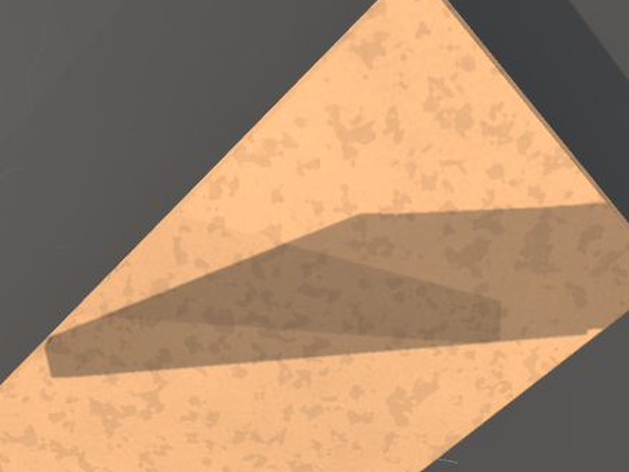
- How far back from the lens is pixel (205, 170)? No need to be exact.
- 11 centimeters
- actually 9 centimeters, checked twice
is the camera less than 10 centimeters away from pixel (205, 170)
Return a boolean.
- true
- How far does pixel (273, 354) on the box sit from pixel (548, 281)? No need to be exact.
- 4 centimeters
